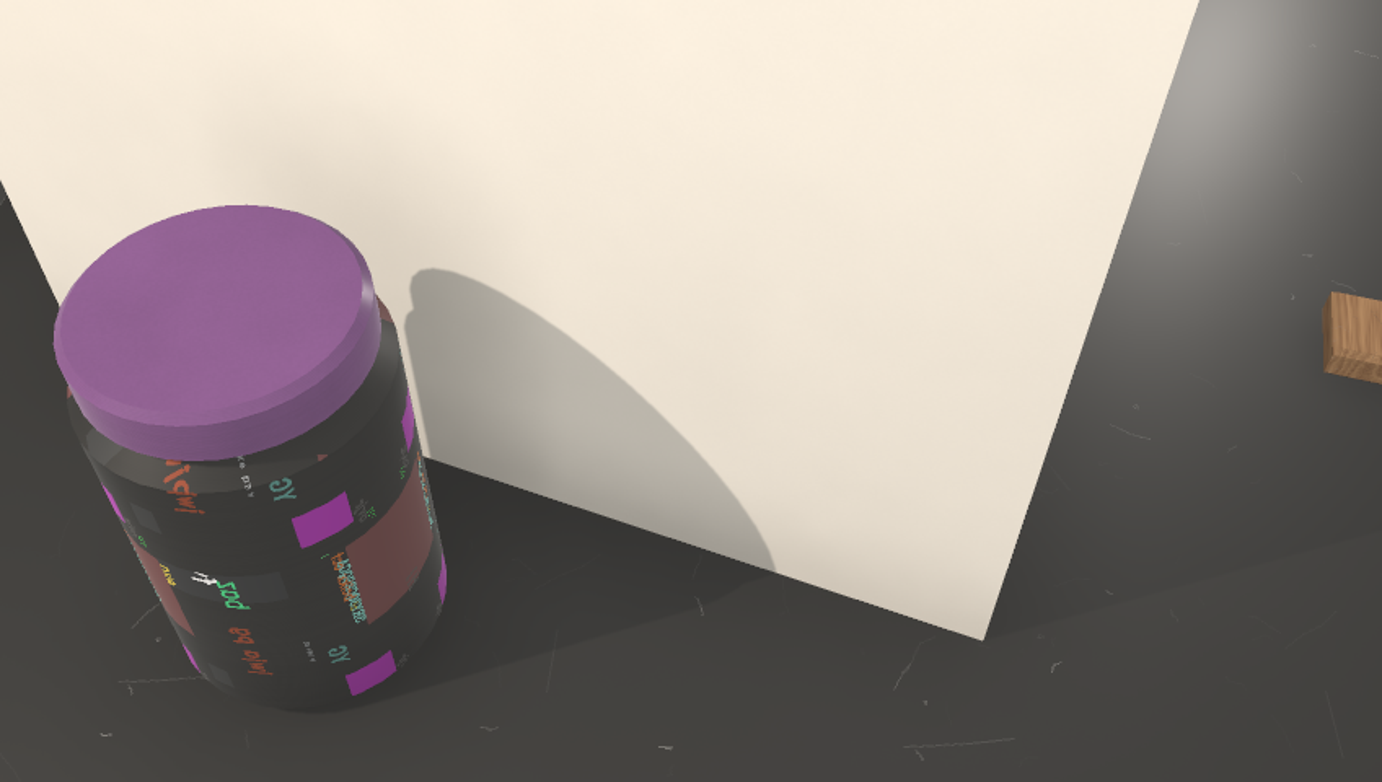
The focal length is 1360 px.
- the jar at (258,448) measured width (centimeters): 7
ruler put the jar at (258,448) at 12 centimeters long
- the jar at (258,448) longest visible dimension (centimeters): 12
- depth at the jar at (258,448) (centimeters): 26
